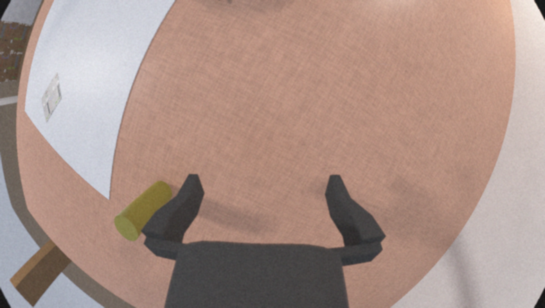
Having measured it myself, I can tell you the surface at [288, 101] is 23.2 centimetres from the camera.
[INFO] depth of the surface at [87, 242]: 29.5 centimetres
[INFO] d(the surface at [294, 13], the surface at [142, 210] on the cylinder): 31.4 centimetres
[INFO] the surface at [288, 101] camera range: 23.2 centimetres
